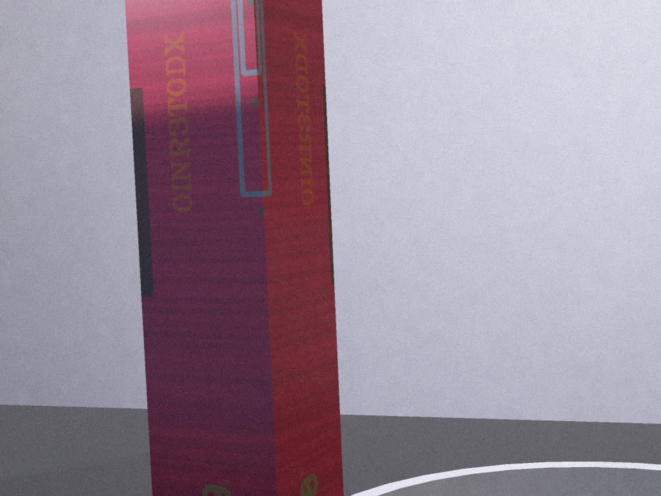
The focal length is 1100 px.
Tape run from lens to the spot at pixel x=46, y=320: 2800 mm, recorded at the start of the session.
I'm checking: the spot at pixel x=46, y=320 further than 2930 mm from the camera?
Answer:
No.
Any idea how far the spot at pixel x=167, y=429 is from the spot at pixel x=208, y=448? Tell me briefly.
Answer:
13 mm
